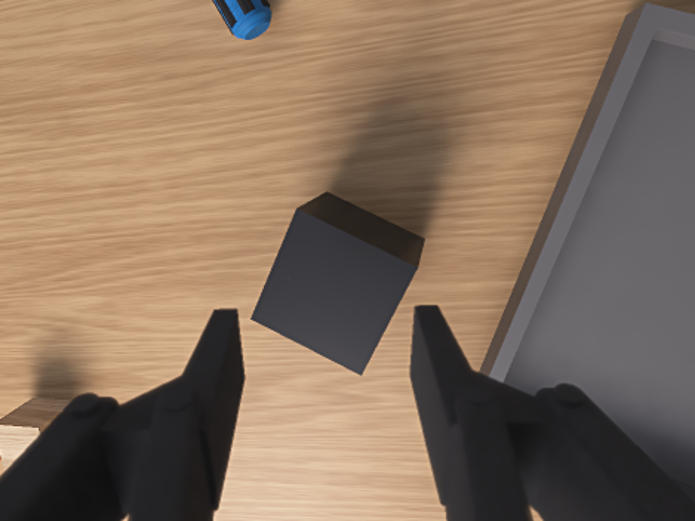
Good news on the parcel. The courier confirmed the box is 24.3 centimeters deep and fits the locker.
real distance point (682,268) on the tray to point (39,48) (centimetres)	30.5
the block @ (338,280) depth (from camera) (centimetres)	20.1
